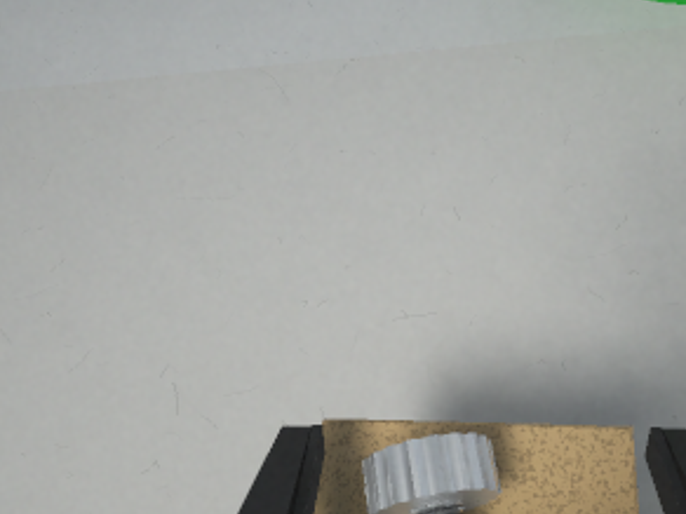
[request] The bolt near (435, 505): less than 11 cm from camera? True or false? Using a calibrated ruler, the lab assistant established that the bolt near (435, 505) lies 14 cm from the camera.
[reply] False.
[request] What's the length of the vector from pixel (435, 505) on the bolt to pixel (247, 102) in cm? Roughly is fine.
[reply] Around 27 cm.
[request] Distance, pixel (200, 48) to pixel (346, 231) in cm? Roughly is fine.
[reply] Around 15 cm.
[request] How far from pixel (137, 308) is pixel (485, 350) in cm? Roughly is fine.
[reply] Around 15 cm.
